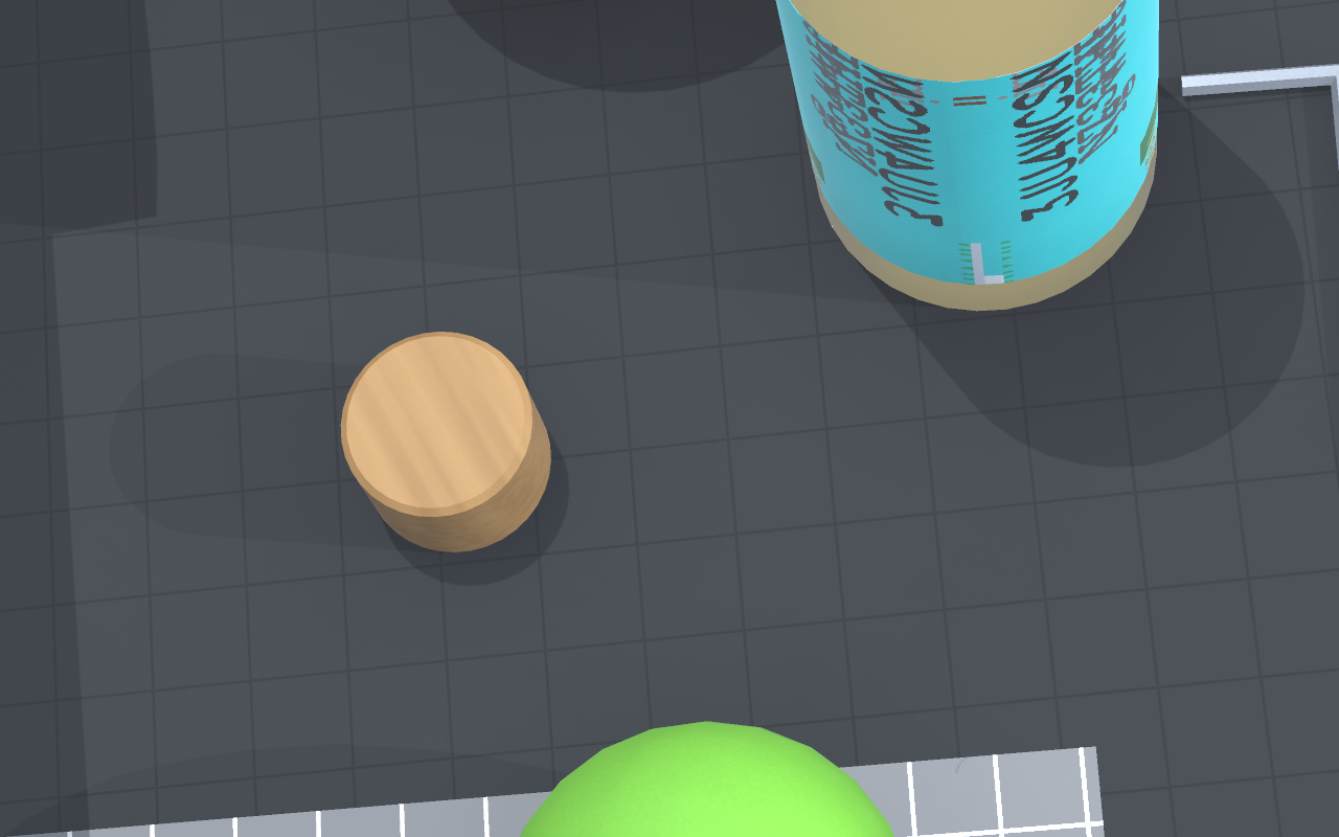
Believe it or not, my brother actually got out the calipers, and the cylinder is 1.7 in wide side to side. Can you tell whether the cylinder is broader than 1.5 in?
yes

